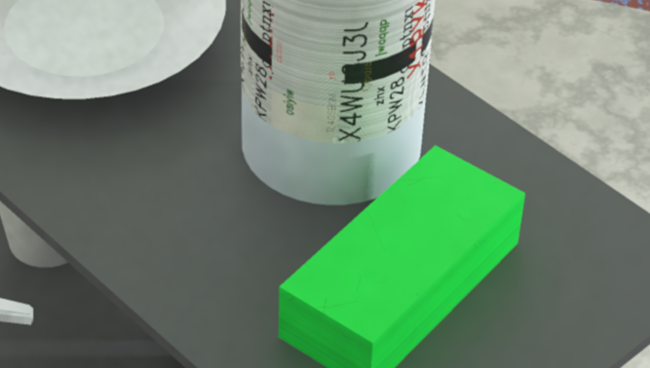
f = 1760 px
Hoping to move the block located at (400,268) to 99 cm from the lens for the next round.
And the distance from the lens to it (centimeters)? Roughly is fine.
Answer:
76
